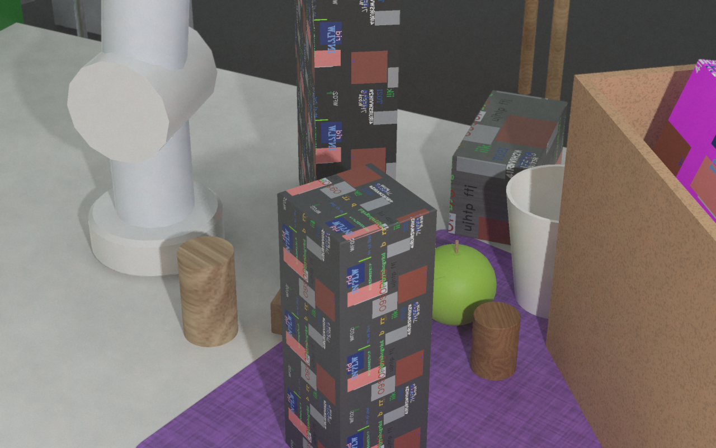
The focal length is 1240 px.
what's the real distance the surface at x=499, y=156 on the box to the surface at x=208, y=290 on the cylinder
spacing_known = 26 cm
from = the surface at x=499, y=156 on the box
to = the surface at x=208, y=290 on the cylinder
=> 26 cm.
